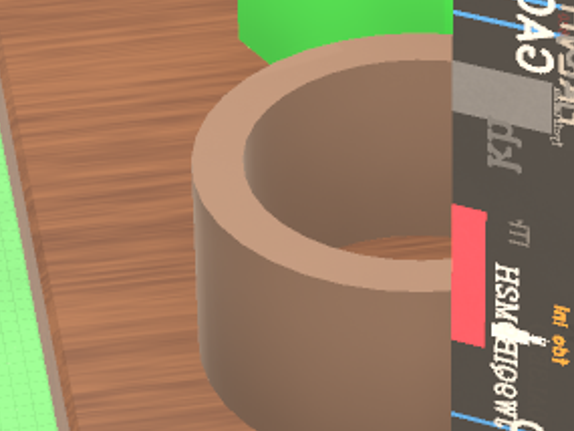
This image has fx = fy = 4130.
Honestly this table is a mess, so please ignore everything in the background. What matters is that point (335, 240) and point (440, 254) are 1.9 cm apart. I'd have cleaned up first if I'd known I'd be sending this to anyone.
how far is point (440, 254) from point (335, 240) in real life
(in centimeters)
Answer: 1.9 cm
